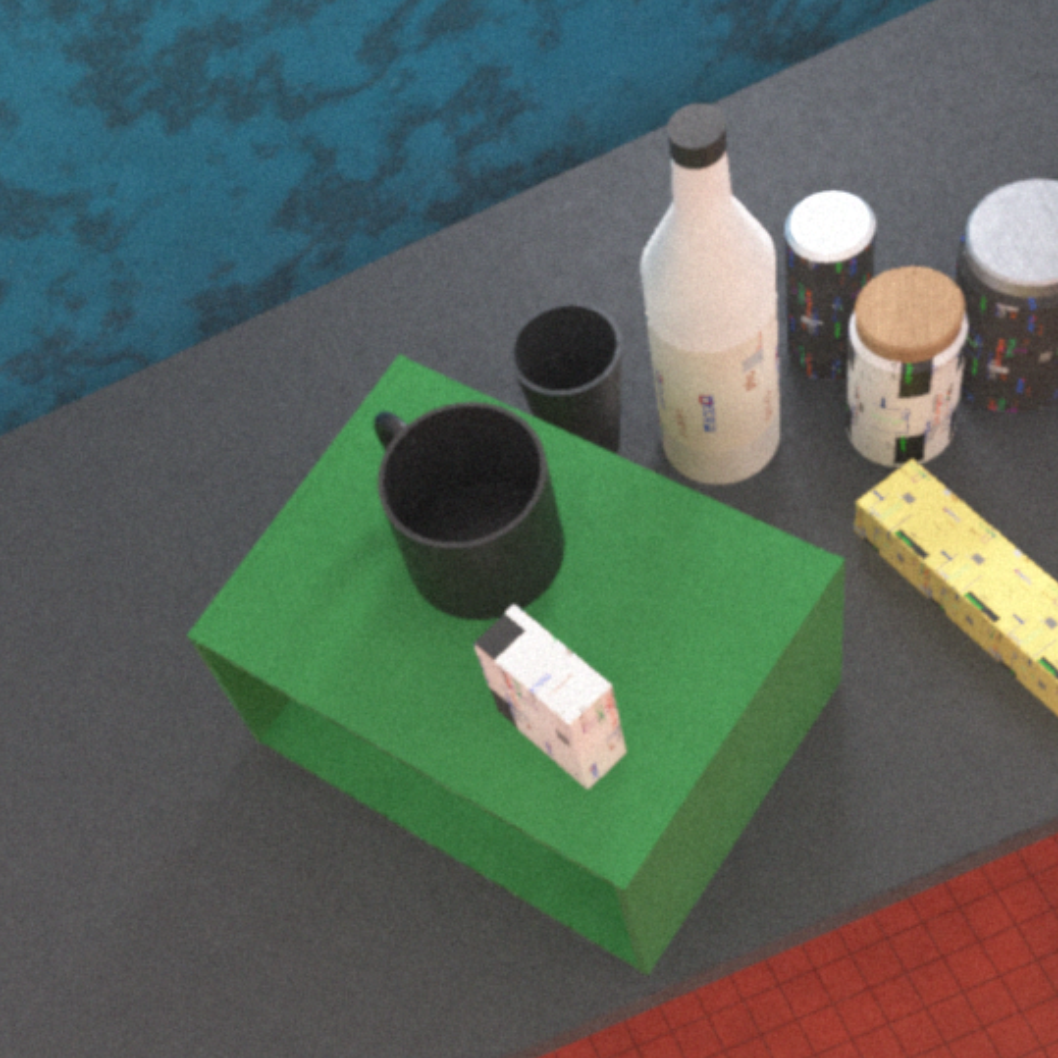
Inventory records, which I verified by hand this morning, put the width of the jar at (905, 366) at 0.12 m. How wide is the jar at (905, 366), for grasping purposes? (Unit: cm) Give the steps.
True span = 12.0 cm (given)
No estimate is needed, so the answer is 12.0 cm.
